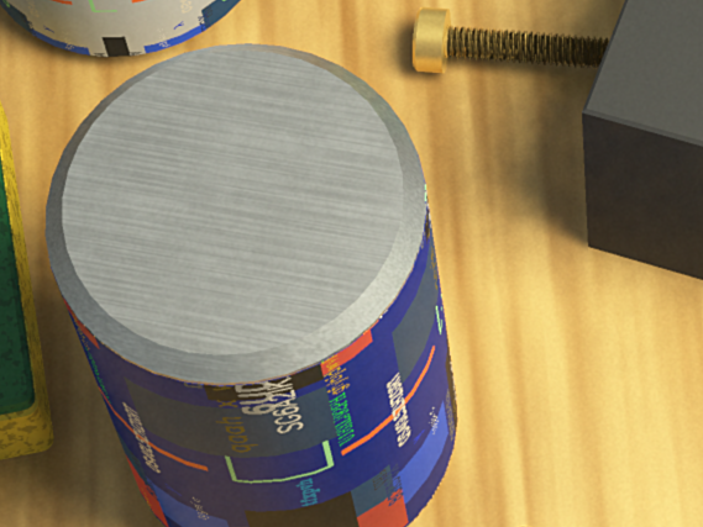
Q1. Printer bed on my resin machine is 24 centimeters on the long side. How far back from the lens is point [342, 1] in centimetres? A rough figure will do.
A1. approximately 73 centimeters

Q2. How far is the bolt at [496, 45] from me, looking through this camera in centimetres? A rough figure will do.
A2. approximately 71 centimeters

